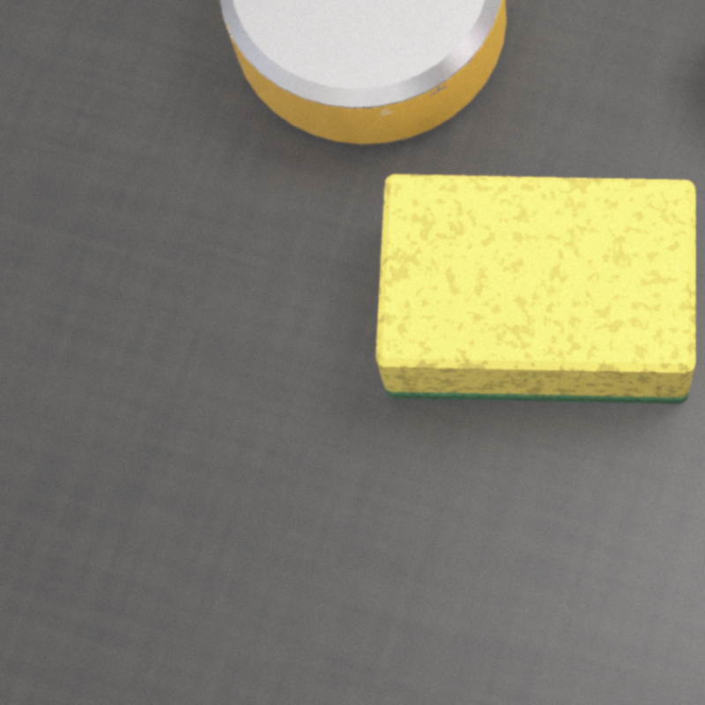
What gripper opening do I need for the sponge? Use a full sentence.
The span of the sponge from edge to edge is 8.8 centimeters.

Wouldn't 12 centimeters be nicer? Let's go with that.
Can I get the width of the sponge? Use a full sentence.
Measured across, the sponge comes to 8.8 centimeters.

